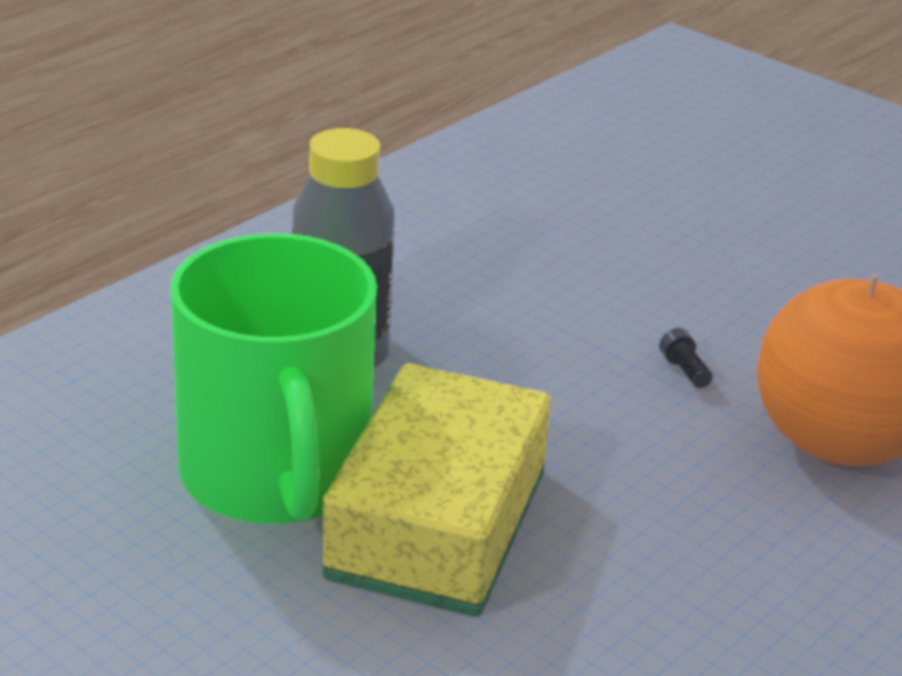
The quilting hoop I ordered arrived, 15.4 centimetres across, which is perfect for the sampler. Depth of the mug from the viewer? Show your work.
True span ≈ 11.9 cm
Edge pixels: (272, 233), (272, 523)
Span in pixels = 523 - 233 = 290 px
Focal length ≈ 1800 px
Distance from the camera = focal length * true span / span in pixels = 1800 * 11.9 / 290 = 73.9 cm
